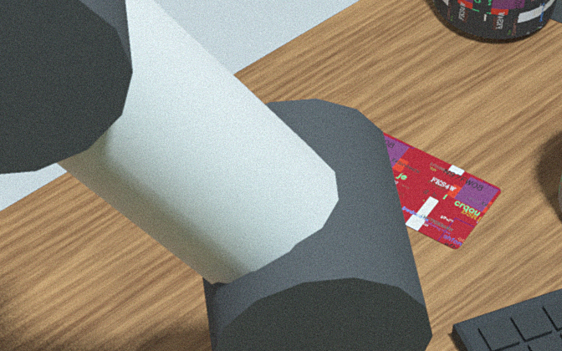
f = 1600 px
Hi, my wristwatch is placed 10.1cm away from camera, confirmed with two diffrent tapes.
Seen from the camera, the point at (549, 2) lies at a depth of 98.8cm.
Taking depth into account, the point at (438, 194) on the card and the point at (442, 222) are 2.1cm apart.
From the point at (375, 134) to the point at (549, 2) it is 34.9cm.
